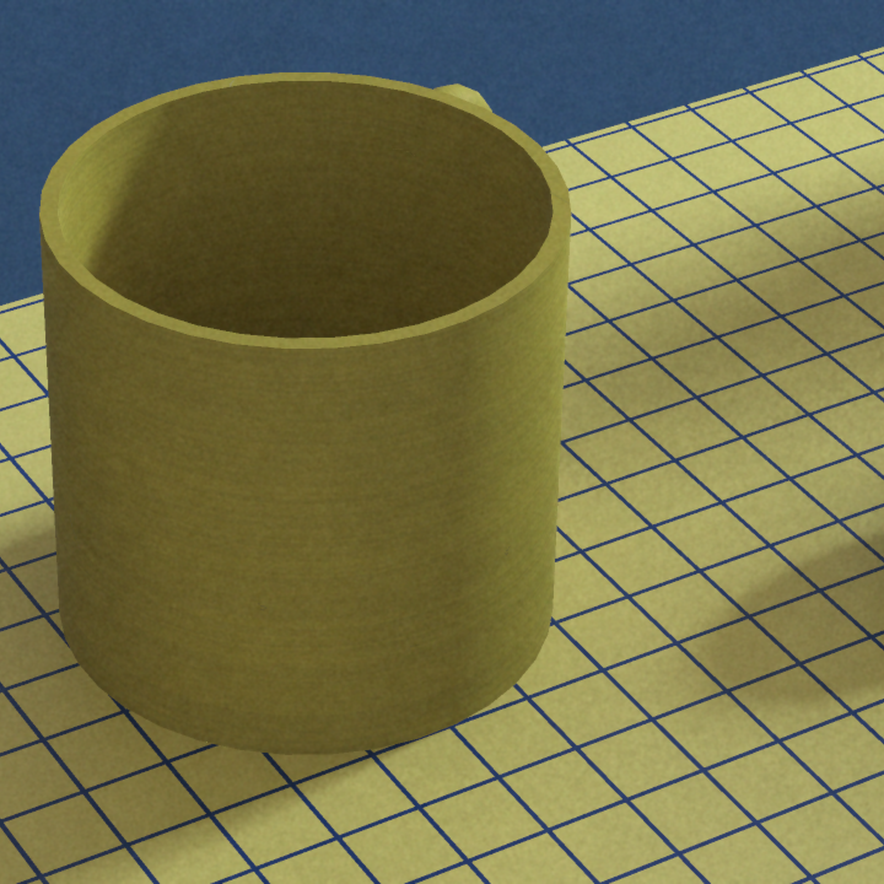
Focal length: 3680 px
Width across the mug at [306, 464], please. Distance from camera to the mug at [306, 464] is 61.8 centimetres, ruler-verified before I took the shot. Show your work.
Distance = 61.8 cm (your figure)
Edge pixels: (49, 413), (561, 413)
Apparent span = 561 - 49 = 512 px
Real span = distance * apparent span / focal length = 61.8 * 512 / 3680 = 8.6 cm
